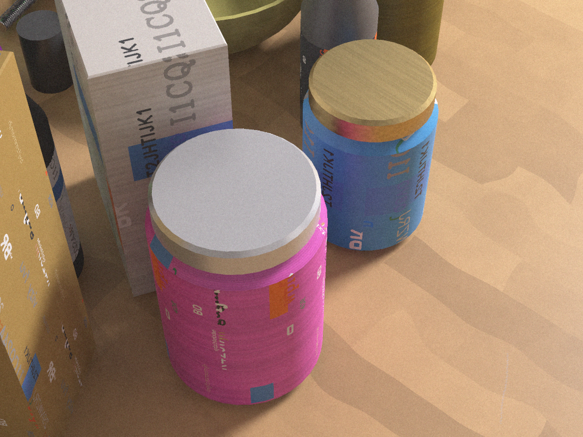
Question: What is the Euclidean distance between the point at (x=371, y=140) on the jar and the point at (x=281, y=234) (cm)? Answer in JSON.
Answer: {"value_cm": 10}

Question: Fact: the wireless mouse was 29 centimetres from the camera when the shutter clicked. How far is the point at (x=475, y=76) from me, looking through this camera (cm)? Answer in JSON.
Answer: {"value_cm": 64.1}

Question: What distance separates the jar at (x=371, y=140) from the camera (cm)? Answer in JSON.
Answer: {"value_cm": 47.9}

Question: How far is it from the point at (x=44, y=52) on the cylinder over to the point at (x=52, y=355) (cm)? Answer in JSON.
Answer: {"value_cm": 23.6}

